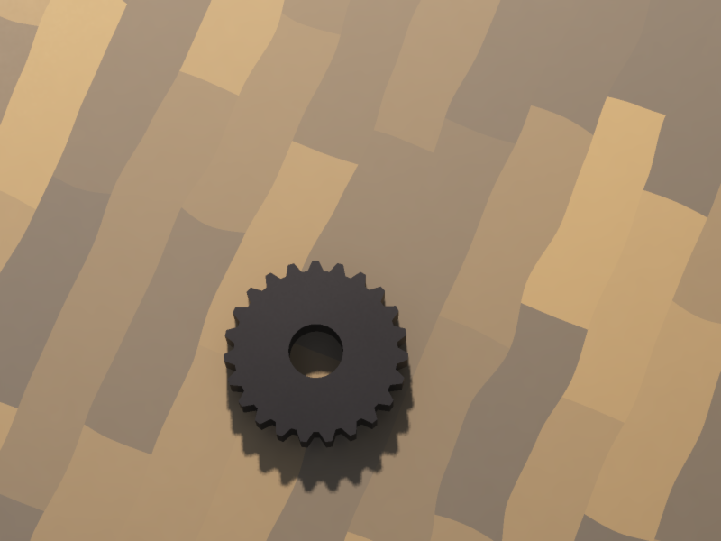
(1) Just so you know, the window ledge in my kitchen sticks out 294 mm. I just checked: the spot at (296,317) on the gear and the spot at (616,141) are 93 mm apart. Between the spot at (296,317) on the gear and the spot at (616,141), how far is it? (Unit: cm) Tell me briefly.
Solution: 9.3 centimeters
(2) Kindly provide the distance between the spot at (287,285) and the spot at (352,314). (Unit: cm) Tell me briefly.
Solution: Straight line: 1.8 centimeters.
